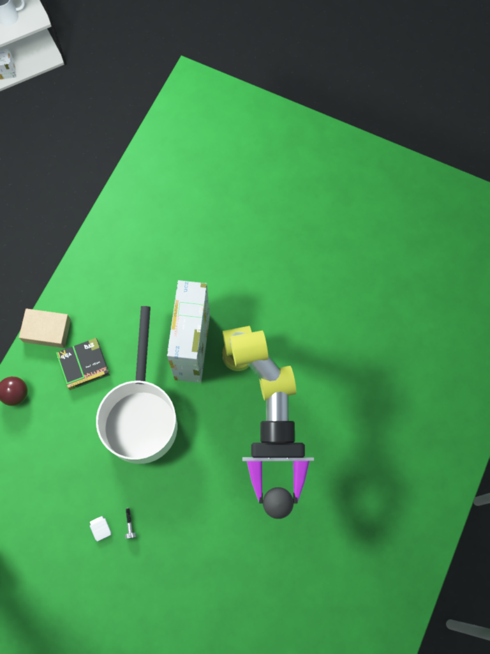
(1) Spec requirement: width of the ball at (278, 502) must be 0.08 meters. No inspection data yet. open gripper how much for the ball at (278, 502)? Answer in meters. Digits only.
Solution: 0.05
